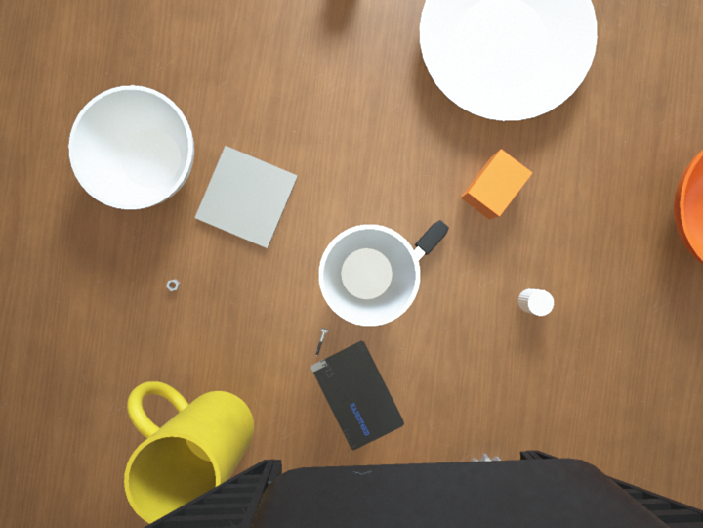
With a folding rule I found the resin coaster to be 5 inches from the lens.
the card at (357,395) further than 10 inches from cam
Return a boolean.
true
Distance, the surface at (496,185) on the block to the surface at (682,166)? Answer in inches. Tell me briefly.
7.1 inches
